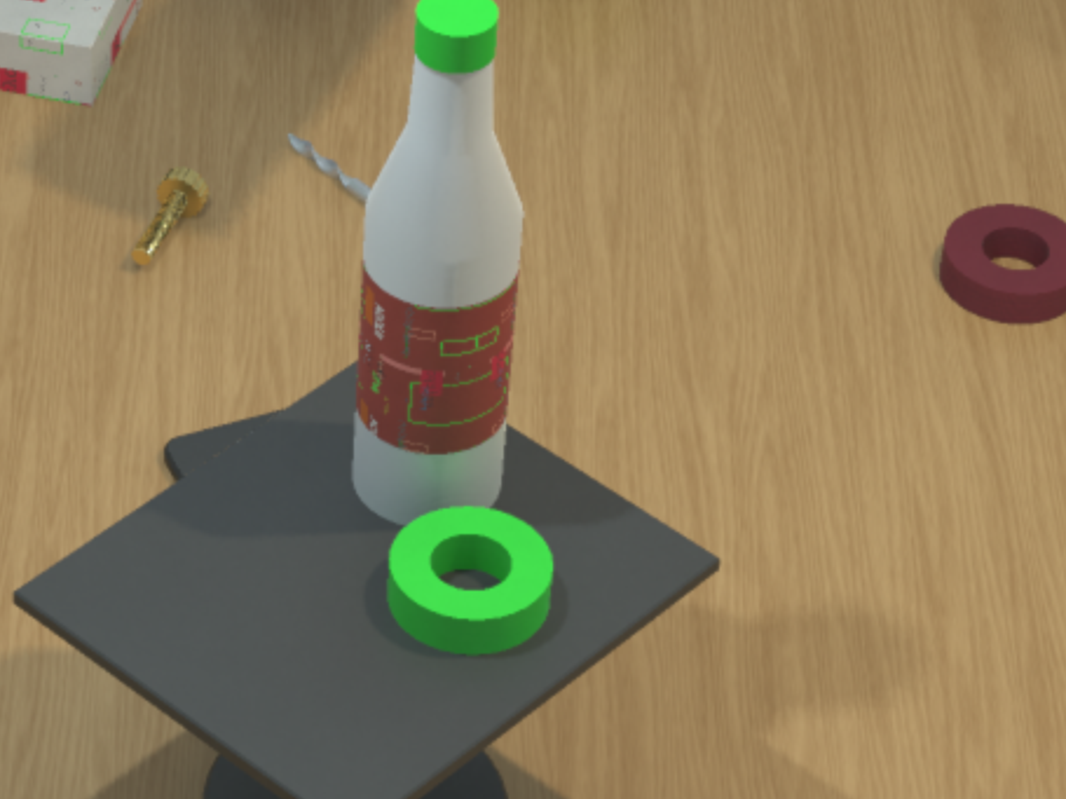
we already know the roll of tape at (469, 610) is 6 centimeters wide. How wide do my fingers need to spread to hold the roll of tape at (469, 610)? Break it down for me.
Physical span = 6.0 cm (your figure)
There's nothing to calculate: the width is 6.0 cm.
